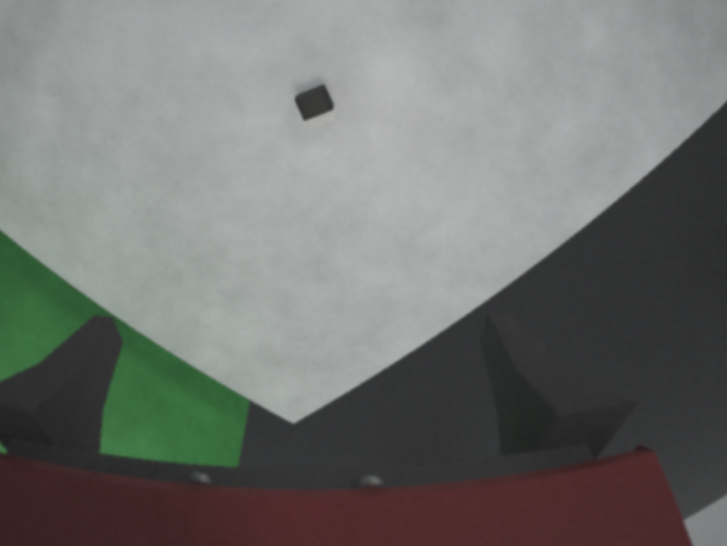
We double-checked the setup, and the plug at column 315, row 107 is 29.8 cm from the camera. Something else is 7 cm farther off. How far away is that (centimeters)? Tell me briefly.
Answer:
That comes to 36.8 cm.
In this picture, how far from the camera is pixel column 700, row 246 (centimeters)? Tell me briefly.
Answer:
It's 105 cm away.
